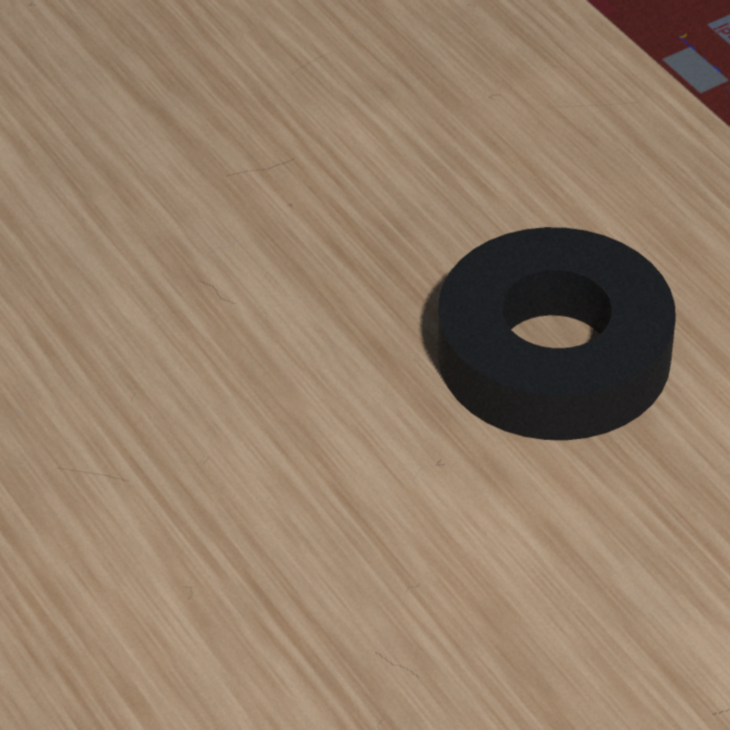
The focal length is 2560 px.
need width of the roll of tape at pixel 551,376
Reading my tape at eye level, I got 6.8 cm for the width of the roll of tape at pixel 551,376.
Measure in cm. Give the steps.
Real size ≈ 6.8 cm, as given
No estimate is needed, so the answer is 6.8 cm.
